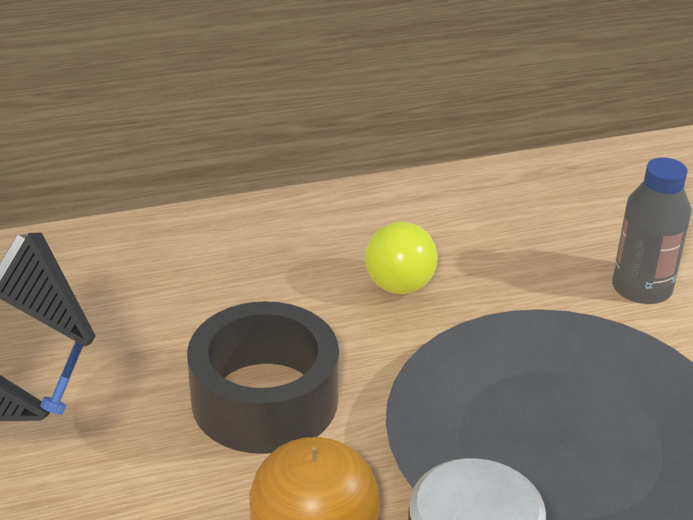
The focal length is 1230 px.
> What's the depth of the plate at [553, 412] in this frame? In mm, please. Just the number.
872
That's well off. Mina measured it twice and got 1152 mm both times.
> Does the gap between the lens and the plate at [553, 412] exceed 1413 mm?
No
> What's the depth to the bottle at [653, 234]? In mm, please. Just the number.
1234
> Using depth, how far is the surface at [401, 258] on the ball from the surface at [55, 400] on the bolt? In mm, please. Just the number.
504
